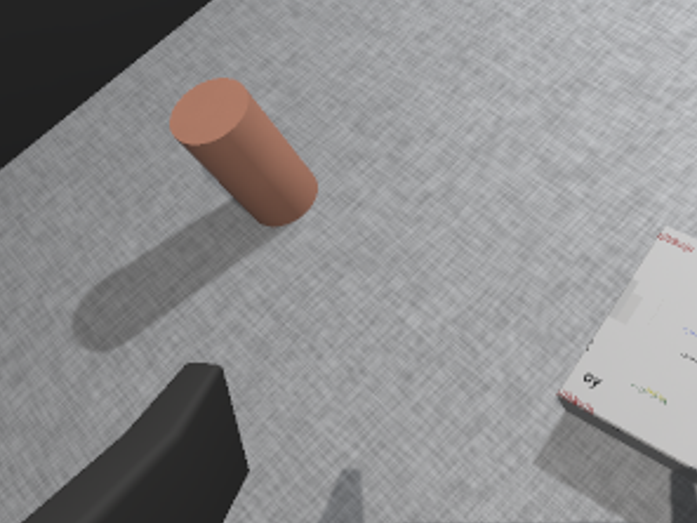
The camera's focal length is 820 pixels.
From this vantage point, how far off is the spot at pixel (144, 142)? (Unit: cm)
51.2
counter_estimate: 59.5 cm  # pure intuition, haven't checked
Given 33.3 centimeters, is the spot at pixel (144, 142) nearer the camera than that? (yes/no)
no
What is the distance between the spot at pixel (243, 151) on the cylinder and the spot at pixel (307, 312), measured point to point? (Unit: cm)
7.8
